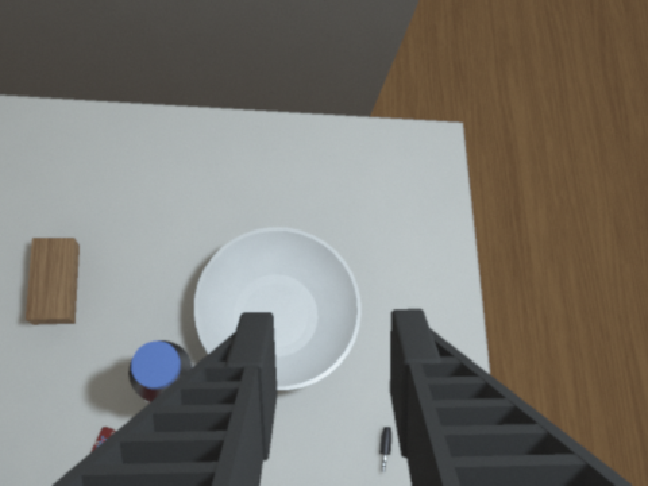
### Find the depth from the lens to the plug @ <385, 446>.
Depth: 507 mm.

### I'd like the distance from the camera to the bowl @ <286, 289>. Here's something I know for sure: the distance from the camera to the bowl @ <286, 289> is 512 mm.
I'll go with the given 512 mm.

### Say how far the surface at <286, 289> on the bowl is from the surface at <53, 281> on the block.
Straight line: 177 mm.

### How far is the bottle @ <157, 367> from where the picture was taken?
It's 383 mm away.

